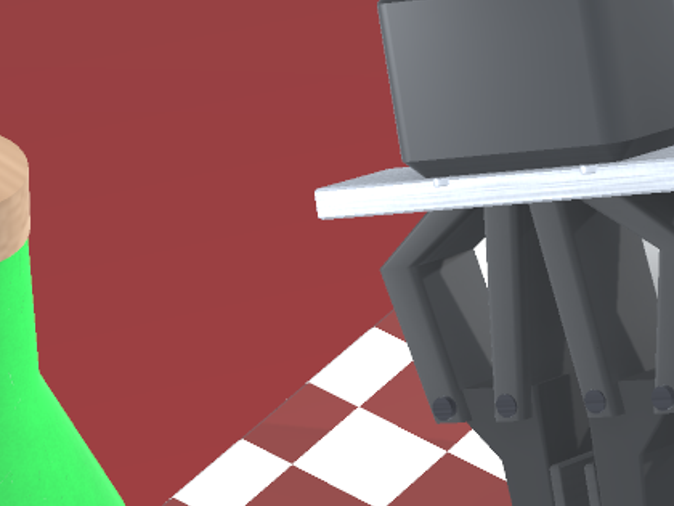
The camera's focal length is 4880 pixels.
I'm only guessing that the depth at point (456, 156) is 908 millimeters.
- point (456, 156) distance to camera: 902 millimeters
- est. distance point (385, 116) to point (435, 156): 2071 millimeters
